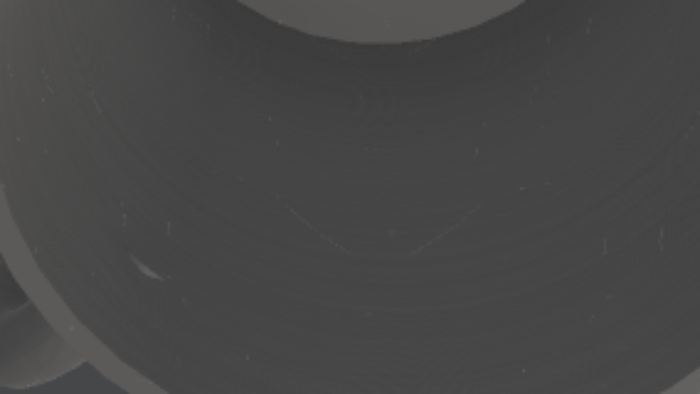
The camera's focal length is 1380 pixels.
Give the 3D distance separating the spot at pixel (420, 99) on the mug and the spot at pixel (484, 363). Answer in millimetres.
67 mm
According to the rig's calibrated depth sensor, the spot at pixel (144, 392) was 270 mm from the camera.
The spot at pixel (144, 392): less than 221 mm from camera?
no
